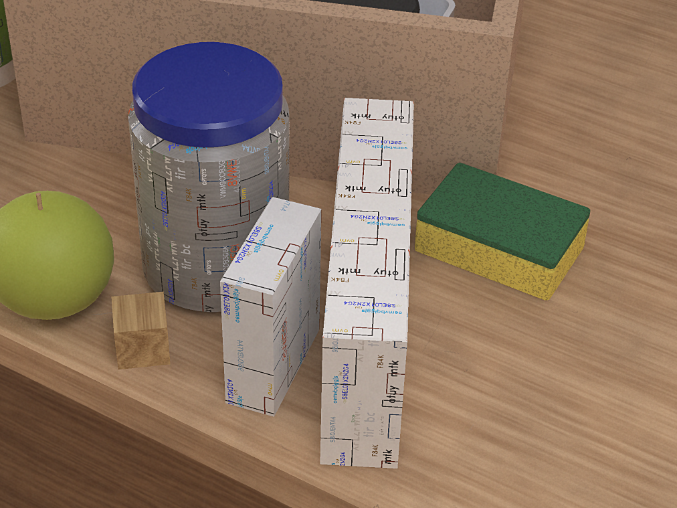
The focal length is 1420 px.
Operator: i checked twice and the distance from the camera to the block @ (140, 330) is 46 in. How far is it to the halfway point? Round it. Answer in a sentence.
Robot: It works out to 23 in.
